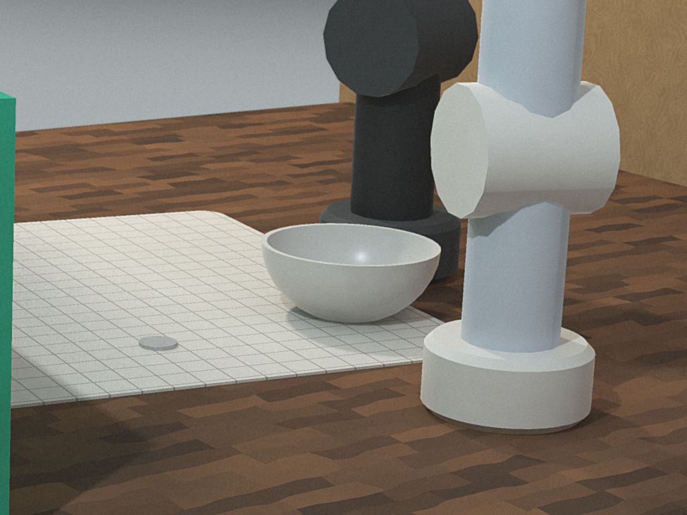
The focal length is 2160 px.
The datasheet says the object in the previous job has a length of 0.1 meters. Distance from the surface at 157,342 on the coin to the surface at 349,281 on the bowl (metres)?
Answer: 0.106 meters
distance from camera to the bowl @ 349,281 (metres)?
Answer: 1.115 meters
